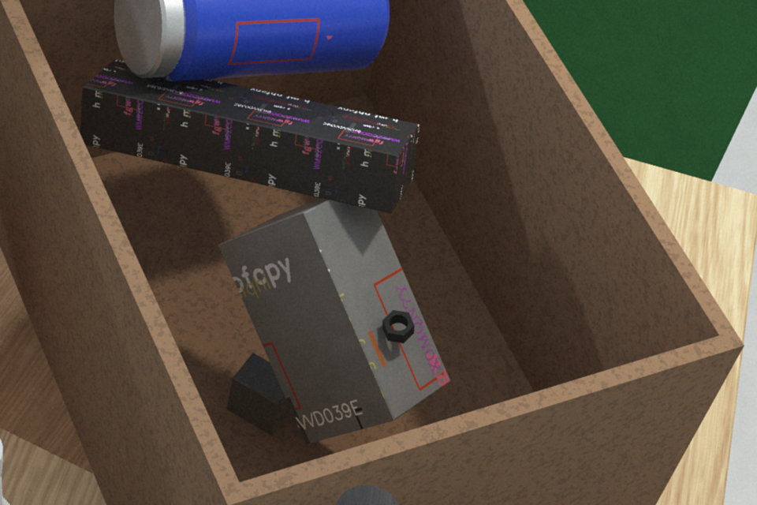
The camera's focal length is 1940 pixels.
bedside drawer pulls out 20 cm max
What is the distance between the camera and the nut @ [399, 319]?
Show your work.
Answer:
Actual size ≈ 1.8 cm
Edge pixels: (383, 325), (413, 328)
Apparent size = √((413 − 383)² + (328 − 325)²) = 30 px
Distance from the camera = focal length × actual size ÷ apparent size = 1940 × 1.8 ÷ 30 = 116.4 cm
